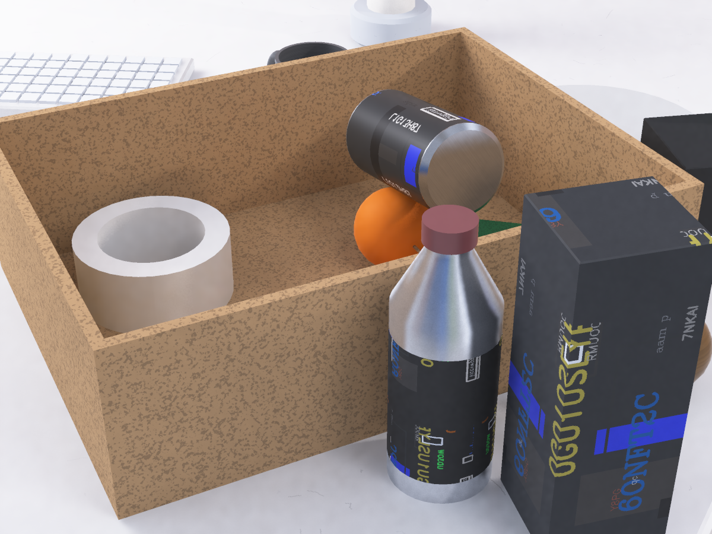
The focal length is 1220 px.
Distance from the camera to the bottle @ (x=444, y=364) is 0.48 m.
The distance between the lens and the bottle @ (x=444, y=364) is 0.48 m.
